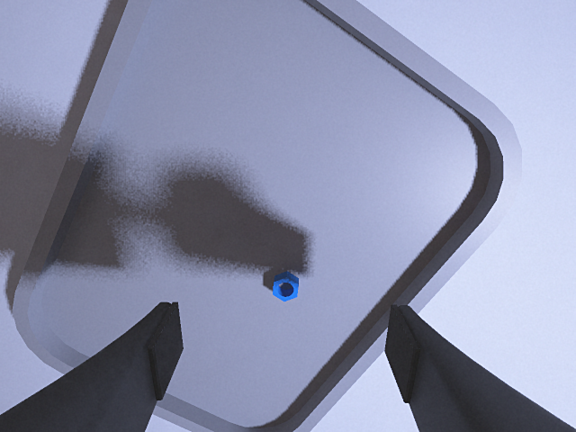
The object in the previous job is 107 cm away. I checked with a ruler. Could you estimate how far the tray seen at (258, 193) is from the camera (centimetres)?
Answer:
11.8 cm.
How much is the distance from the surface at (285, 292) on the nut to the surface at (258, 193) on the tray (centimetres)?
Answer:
4.1 cm.
